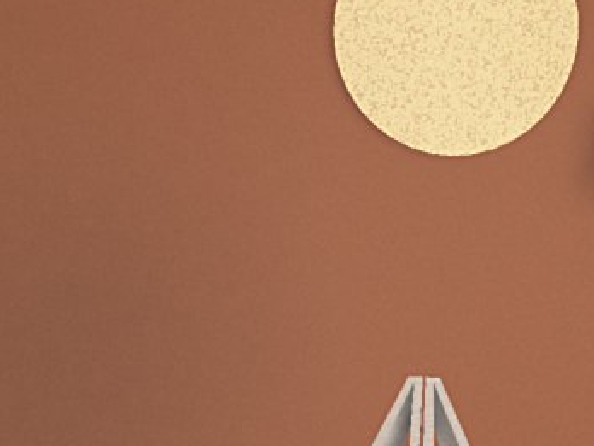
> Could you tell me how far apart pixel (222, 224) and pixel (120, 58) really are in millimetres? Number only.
86
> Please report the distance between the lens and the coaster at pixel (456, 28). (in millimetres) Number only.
230
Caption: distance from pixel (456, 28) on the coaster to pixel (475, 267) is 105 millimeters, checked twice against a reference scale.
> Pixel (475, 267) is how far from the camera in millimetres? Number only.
243
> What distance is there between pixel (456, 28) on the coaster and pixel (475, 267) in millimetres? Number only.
105
